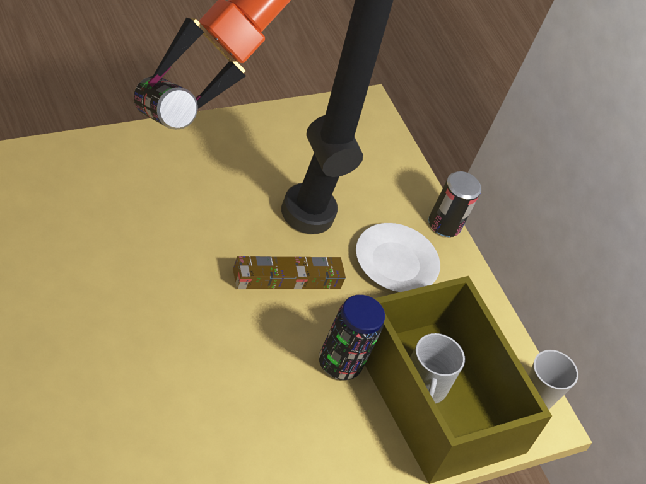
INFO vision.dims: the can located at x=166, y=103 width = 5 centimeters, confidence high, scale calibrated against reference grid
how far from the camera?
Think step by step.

Physical size ~ 5.0 cm (given)
Edge pixels: (156, 121), (175, 83)
Size in the image = sqrt((175 - 156)**2 + (121 - 83)**2) = 42 px
Focal length ~ 1580 px
Distance = focal length * physical size / size in the image = 1580 * 5.0 / 42 = 188.1 cm
